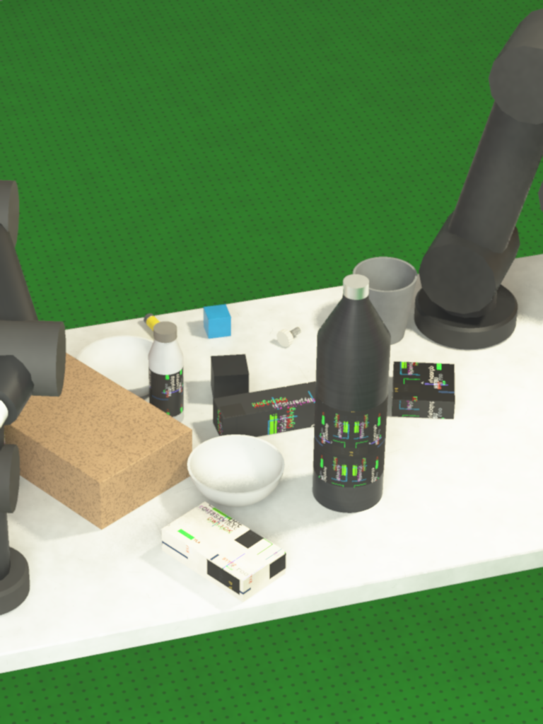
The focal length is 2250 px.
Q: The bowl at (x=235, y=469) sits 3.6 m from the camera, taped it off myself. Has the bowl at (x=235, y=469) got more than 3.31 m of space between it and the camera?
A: yes
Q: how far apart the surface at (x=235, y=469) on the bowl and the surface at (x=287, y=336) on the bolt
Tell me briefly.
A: I get 0.37 m.
